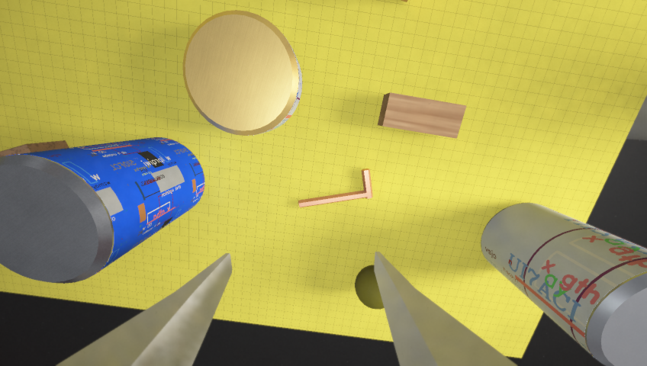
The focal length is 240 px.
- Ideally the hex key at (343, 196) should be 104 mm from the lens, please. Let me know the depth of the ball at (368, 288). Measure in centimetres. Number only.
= 22
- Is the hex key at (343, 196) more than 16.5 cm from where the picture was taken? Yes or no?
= yes
